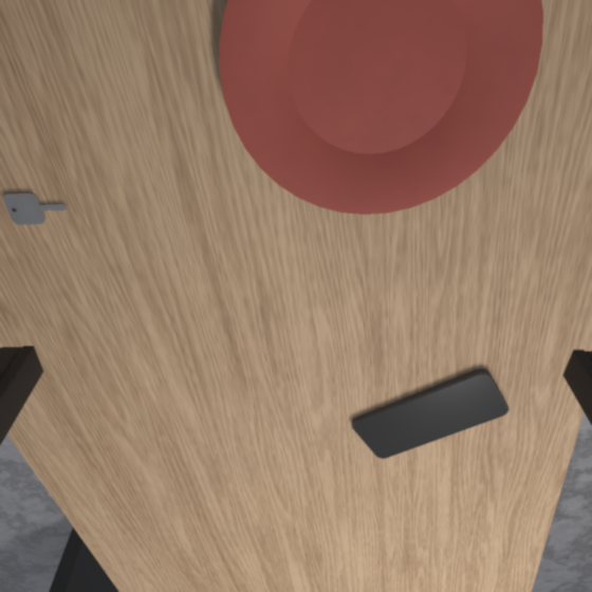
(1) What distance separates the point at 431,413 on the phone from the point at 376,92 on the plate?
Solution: 33.8 cm
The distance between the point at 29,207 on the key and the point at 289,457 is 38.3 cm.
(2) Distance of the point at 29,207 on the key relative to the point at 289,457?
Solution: 38.3 cm
